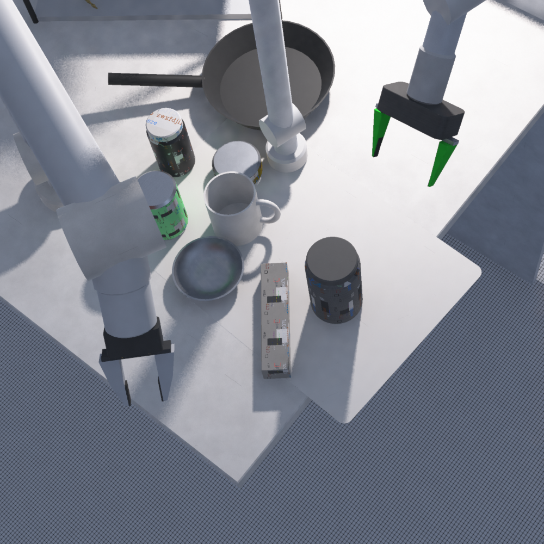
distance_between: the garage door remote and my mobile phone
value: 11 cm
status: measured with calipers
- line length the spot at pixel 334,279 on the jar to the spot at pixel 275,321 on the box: 15 cm
